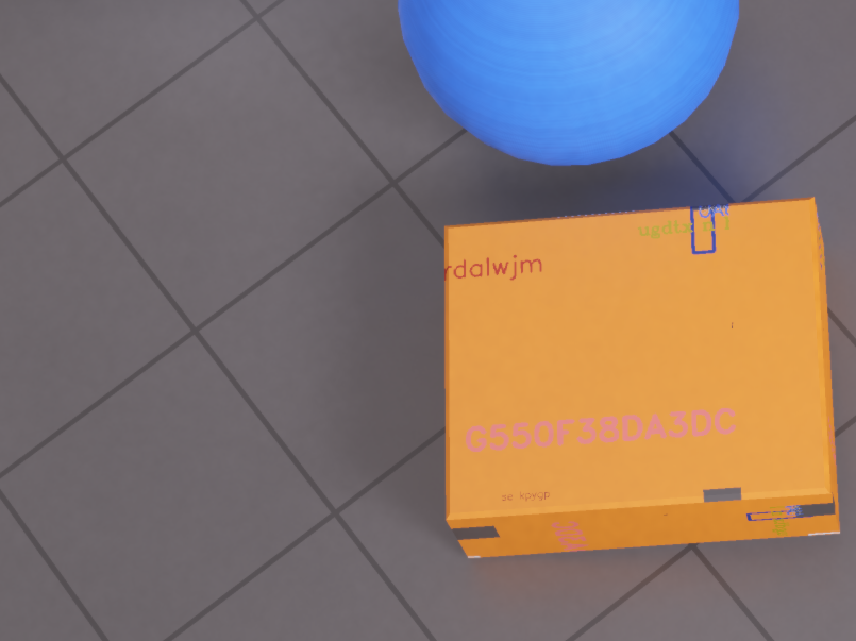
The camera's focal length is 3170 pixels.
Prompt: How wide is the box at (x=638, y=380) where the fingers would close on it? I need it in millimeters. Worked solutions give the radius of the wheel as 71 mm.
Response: ~62 mm.

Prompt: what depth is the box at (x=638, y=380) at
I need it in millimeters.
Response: ~505 mm.

